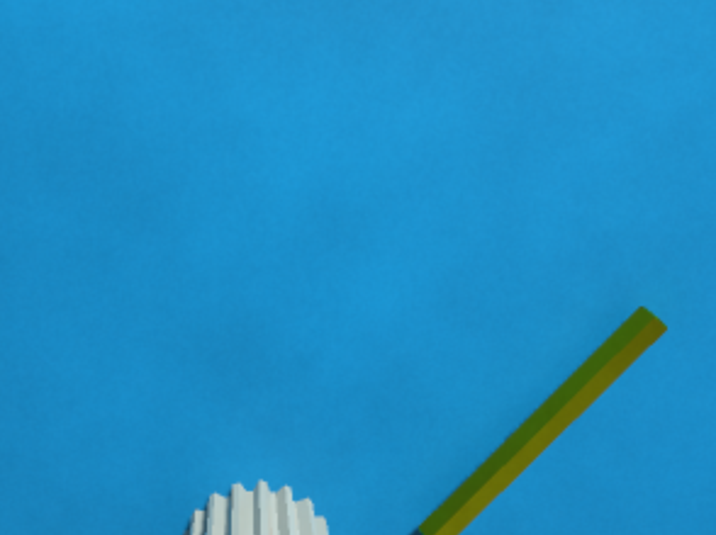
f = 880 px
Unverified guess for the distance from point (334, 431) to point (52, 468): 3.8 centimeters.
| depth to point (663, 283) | 18.1 centimeters |
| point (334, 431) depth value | 18 centimeters |
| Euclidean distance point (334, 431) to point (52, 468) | 5.8 centimeters |
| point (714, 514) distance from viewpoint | 19.5 centimeters |
